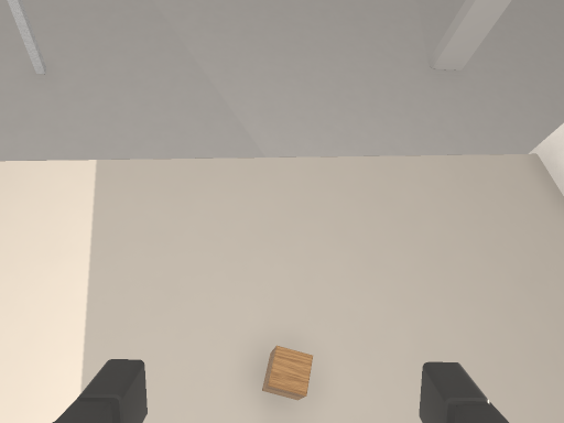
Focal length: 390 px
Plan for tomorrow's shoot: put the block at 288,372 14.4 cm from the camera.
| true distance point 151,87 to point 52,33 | 52.5 cm |
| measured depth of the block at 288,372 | 38.1 cm |
